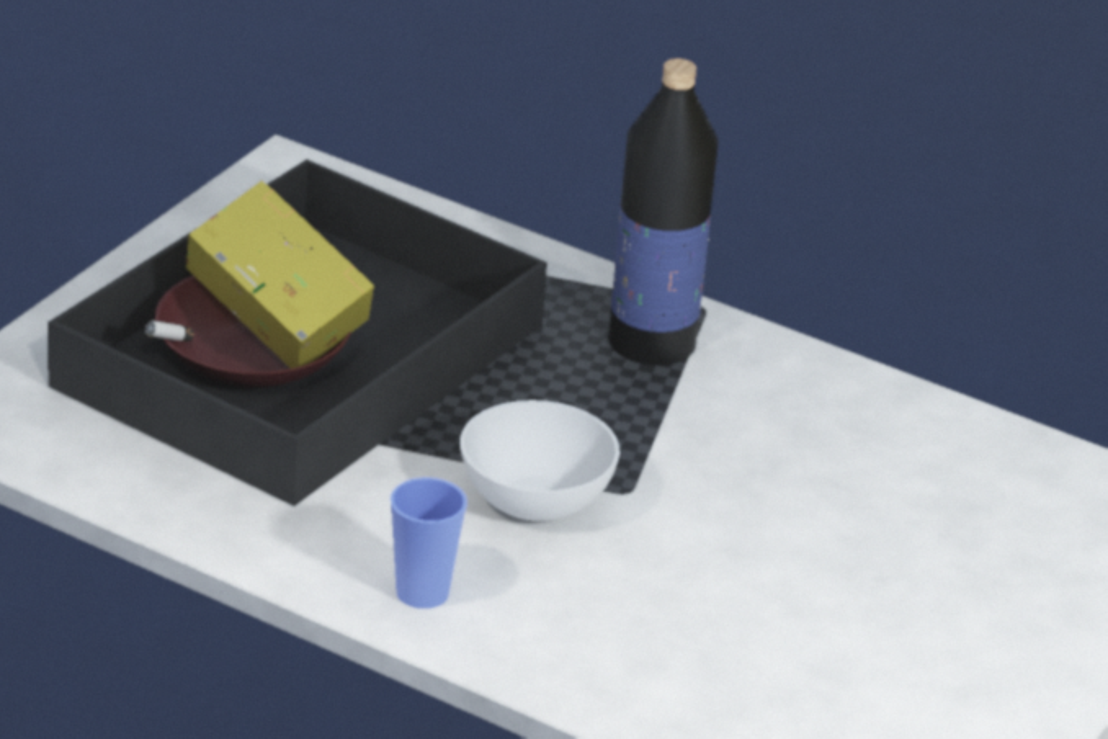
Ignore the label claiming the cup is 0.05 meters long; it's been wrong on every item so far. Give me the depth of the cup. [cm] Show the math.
Actual size ≈ 11.5 cm
Endpoints: (428, 478), (428, 607)
Size in the image = 607 - 478 = 129 px
Focal length ≈ 3810 px
Distance = focal length × actual size / size in the image = 3810 × 11.5 / 129 = 339.7 cm
